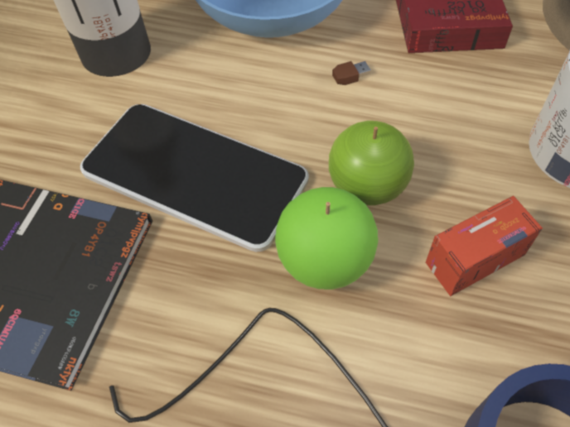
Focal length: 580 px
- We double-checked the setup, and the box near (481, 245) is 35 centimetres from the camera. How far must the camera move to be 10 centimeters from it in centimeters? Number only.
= 25
